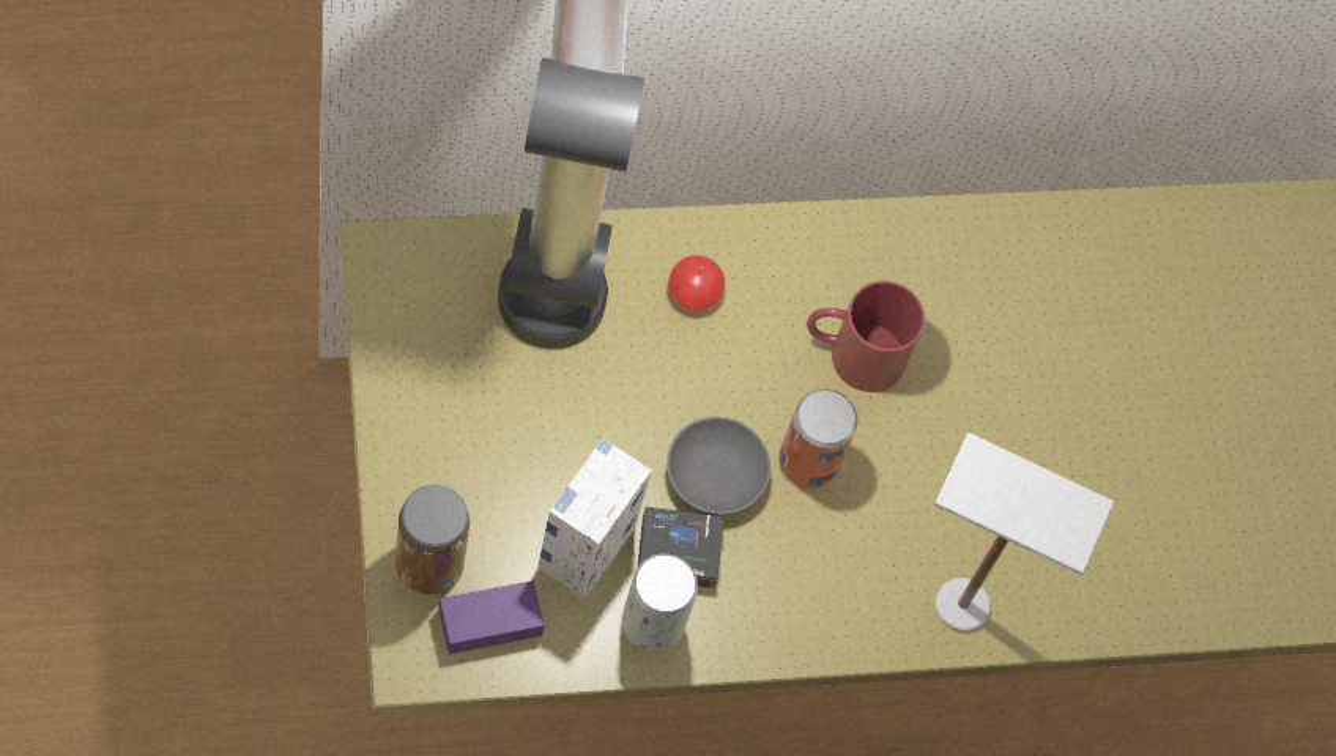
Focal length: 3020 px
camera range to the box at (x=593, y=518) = 2.98 metres
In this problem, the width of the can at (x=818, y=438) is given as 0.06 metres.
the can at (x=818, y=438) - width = 0.06 metres
